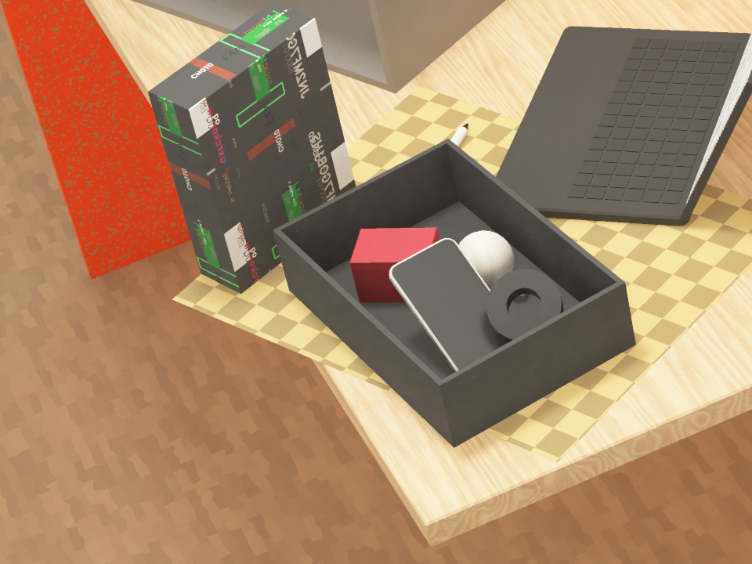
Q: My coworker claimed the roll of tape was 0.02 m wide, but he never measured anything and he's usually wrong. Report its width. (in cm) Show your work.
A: Depth ≈ 258.5 cm
Edges: (489, 318), (553, 282)
Apparent span = √((553 - 489)² + (318 - 282)²) = 73 px
Focal length ≈ 2850 px
Actual span = depth · apparent span / focal length = 258.5 · 73 / 2850 = 6.6 cm
